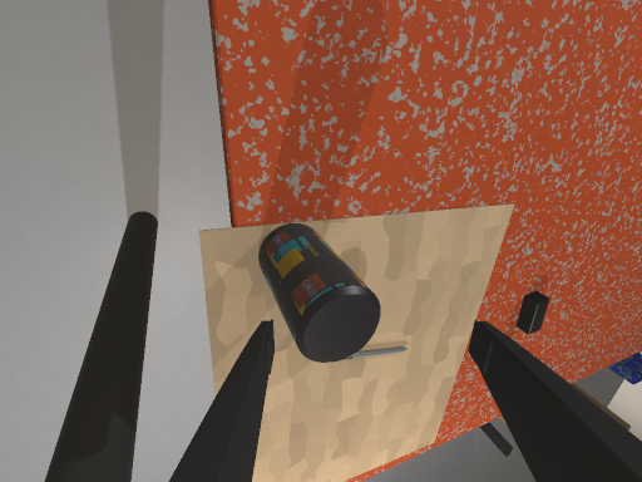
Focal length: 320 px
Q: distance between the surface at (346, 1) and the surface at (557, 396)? ~28.4 cm
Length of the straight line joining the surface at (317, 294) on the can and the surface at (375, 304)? ~4.4 cm
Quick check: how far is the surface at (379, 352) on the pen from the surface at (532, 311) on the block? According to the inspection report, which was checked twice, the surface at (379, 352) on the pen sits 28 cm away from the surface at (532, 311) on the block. 28 cm
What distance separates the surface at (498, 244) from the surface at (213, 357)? ~38.9 cm
